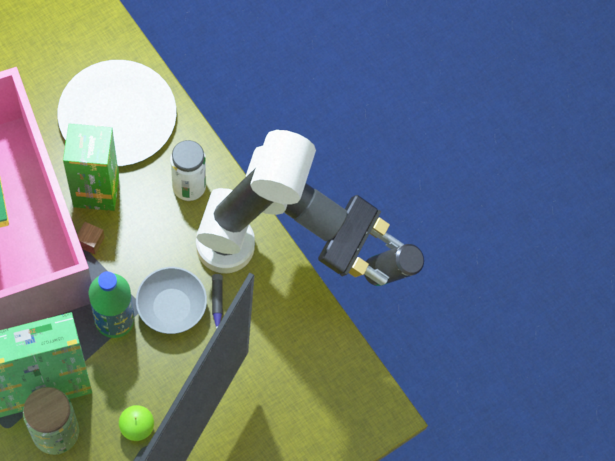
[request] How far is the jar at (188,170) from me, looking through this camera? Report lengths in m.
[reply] 2.6 m
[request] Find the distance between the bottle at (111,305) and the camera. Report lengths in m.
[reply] 2.48 m
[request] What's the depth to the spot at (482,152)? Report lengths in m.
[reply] 3.48 m
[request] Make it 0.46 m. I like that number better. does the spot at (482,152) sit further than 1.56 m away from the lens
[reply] Yes
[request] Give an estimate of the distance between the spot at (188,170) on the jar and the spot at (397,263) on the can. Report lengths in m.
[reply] 0.41 m
